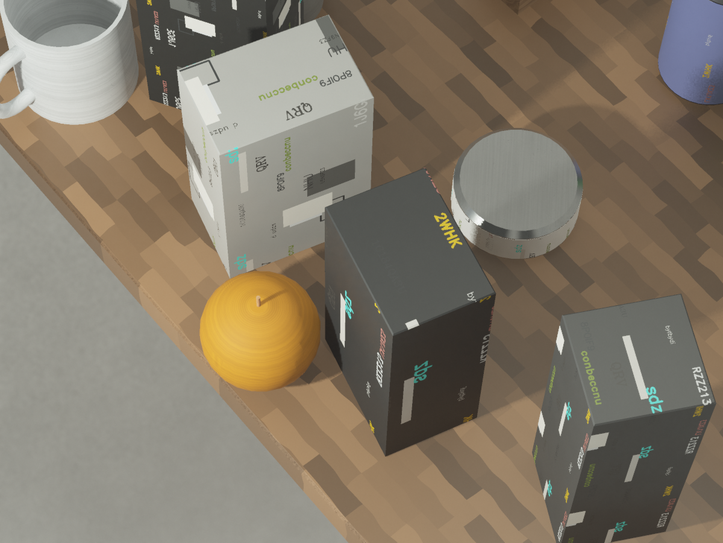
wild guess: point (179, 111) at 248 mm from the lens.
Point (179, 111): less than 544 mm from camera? nope
